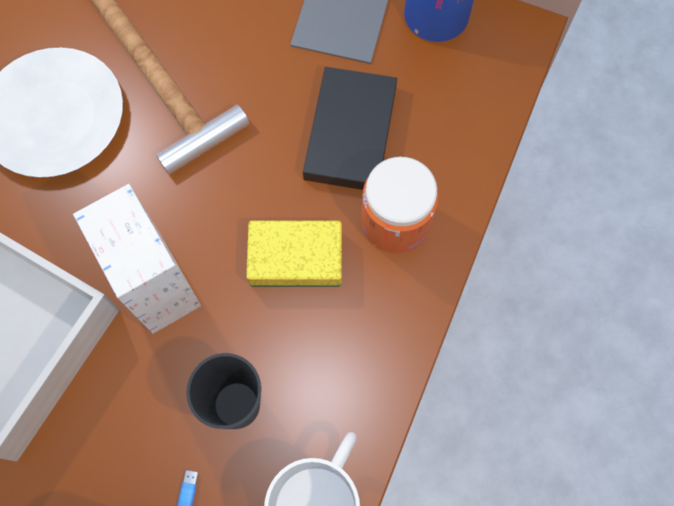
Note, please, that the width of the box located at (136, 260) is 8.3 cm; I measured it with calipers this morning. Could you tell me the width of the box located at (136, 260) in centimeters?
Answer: The box located at (136, 260) has a width of 8.3 cm.
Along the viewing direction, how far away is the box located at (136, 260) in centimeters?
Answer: The distance from the camera to the box located at (136, 260) is 106.4 cm.
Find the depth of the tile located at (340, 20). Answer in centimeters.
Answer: Along the camera's viewing axis, the tile located at (340, 20) is 142.8 cm out.
